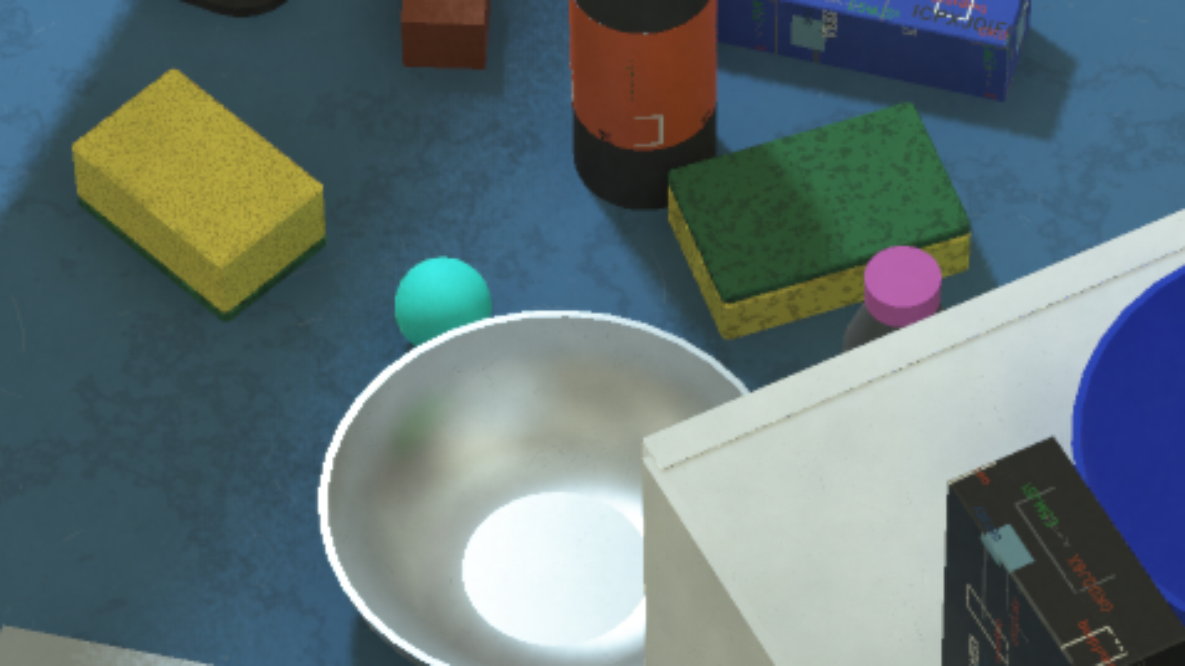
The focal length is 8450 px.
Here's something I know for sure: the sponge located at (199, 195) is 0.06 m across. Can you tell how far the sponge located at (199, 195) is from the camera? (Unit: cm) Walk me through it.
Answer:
True size ≈ 6.0 cm (as stated)
Opposite edges: (147, 257), (251, 130)
Apparent size = √((251 - 147)² + (257 - 130)²) = 164 px
Distance from the camera = focal length × true size / apparent size = 8450 × 6.0 / 164 = 309.1 cm
